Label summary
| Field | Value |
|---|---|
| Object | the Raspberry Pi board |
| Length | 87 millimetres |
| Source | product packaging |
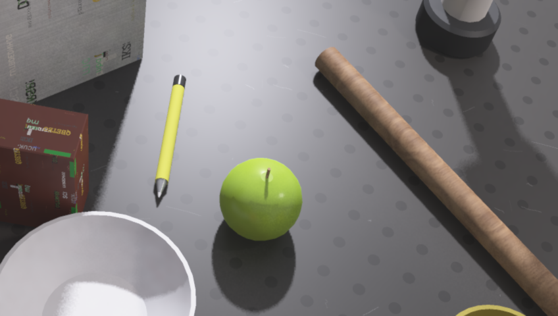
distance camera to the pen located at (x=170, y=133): 698 millimetres
